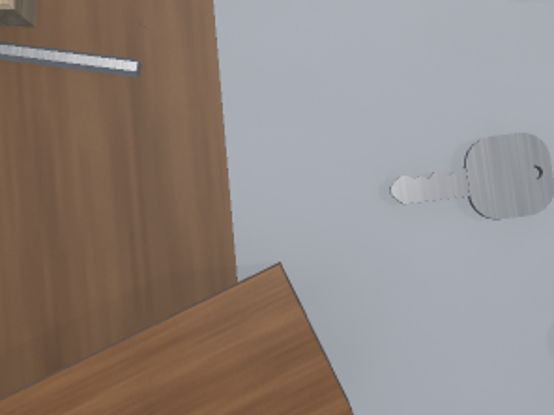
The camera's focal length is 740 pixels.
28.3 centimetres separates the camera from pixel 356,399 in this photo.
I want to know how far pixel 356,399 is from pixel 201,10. 16.3 centimetres
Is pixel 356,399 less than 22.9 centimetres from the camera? No.
